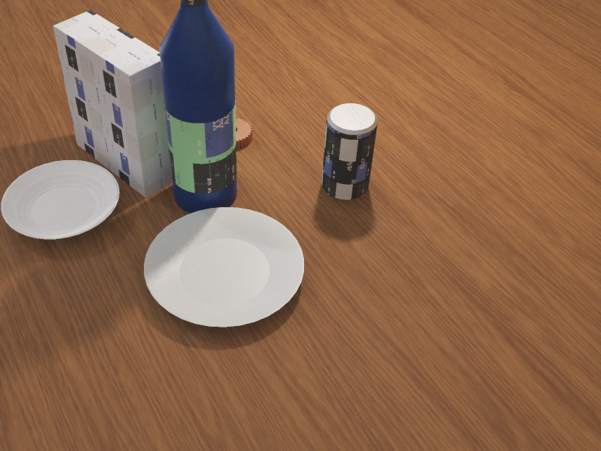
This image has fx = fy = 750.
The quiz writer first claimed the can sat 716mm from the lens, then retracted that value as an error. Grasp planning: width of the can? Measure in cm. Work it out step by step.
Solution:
Depth ≈ 99.0 cm
Edges: (324, 149), (373, 153)
Span in the image = √((373 − 324)² + (153 − 149)²) = 49 px
Actual span = depth × span in the image ÷ focal length = 99.0 × 49 ÷ 750 = 6.5 cm
